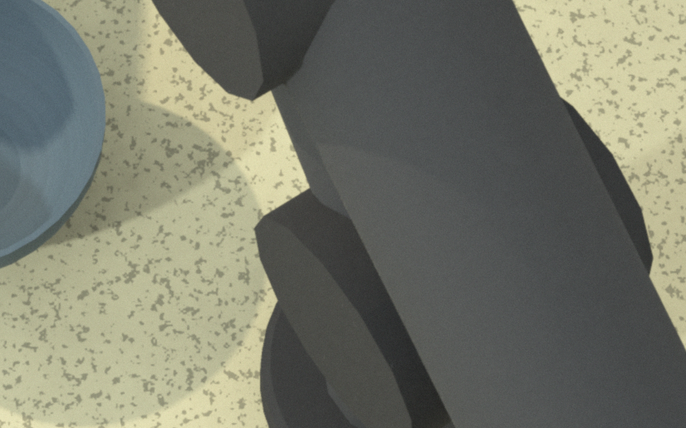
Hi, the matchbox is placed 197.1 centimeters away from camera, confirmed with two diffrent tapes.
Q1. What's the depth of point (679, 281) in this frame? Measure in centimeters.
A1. 79.8

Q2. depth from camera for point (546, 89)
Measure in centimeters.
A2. 50

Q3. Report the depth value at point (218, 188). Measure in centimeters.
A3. 79.7

